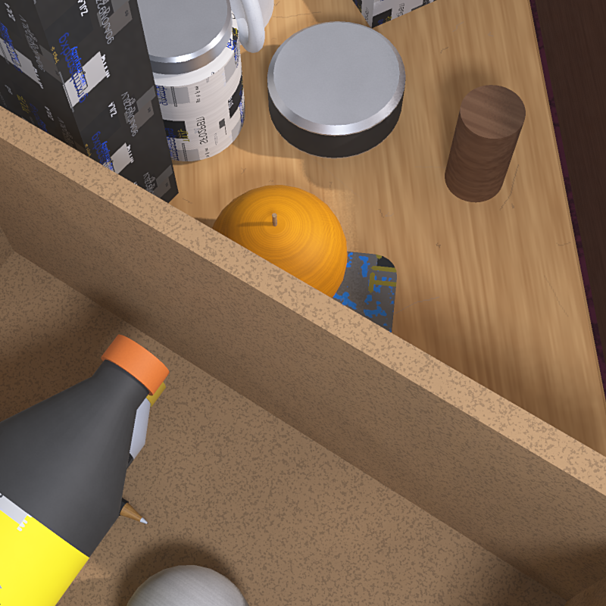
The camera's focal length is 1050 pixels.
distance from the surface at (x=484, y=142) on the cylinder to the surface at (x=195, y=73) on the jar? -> 6.5 inches
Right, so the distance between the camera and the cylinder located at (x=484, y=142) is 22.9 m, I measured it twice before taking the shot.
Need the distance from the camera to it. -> Roughly 22.9 inches. The 22.9 m figure must have the wrong number or unit.
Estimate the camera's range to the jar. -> 23.2 inches
